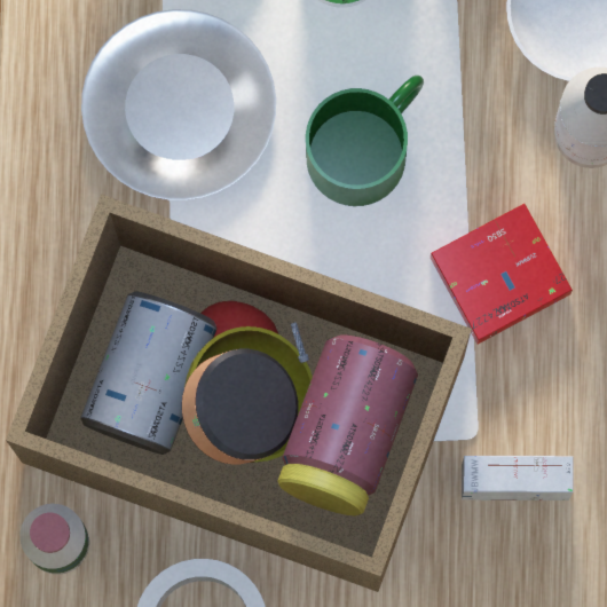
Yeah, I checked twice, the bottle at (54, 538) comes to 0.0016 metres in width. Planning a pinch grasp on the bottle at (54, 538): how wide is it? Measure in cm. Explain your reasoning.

0.0016 metres can't be right, so I'll go by the picture.
Depth: about 321.1 cm
Edges: (29, 558), (80, 520)
Span in pixels = sqrt((80 - 29)^2 + (558 - 520)^2) = 64 px
Focal length: about 4170 px
True span = depth * span in pixels / focal length = 321.1 * 64 / 4170 = 4.9 cm
